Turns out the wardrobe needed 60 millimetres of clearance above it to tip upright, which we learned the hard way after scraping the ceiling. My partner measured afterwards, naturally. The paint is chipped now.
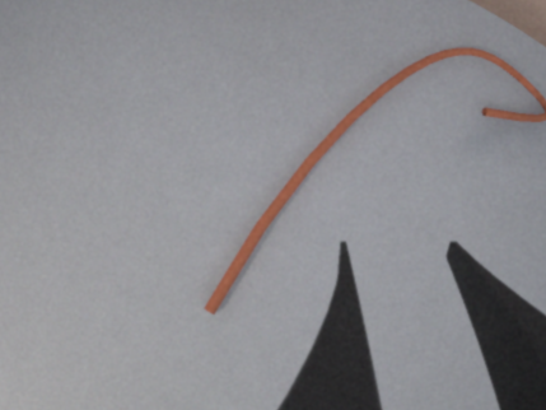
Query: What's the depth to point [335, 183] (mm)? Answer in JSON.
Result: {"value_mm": 196}
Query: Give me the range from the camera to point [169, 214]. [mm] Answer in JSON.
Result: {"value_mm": 190}
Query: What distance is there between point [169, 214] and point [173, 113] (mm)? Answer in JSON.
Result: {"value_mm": 65}
